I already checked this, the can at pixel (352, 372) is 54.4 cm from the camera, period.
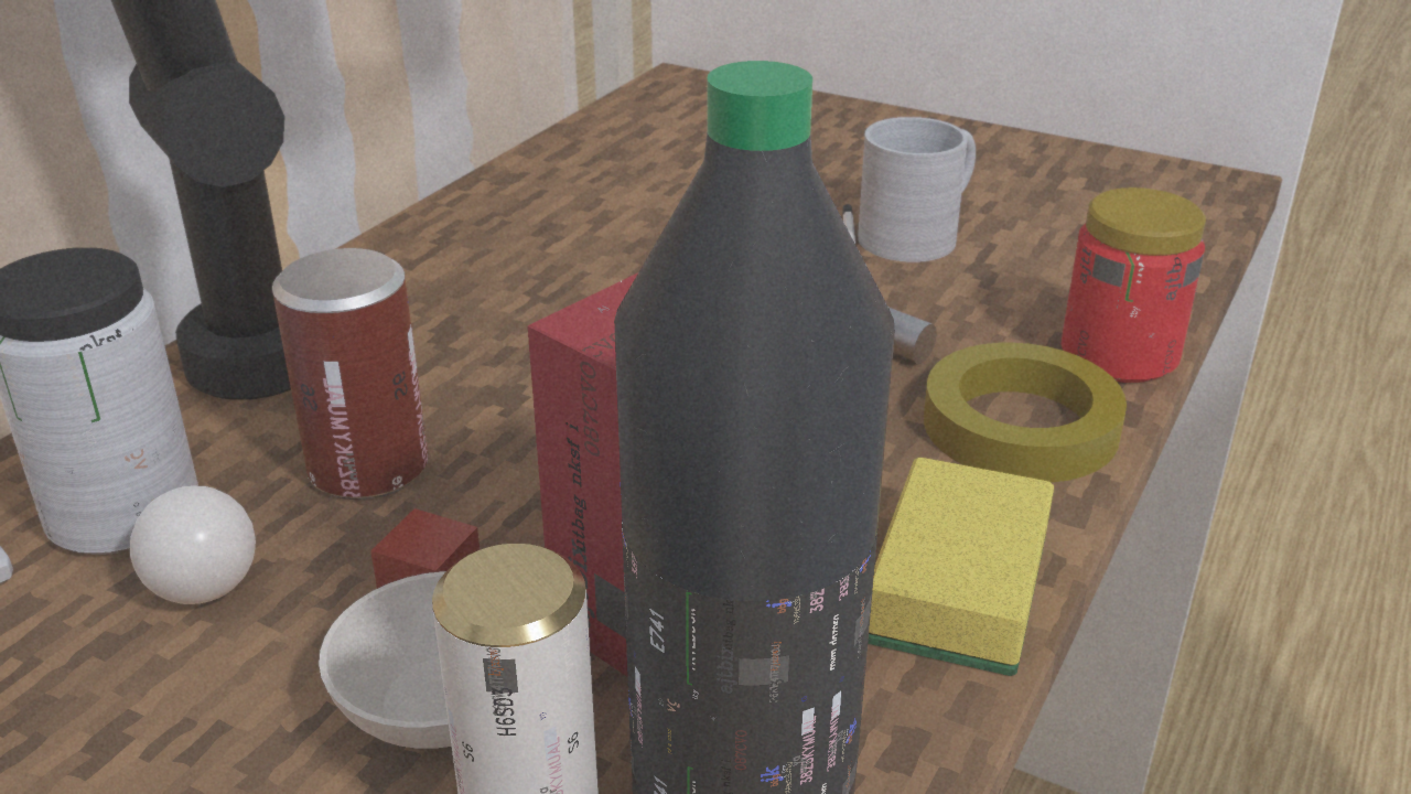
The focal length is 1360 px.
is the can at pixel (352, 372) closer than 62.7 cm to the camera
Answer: Yes.
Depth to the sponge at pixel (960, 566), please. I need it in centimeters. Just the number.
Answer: 50
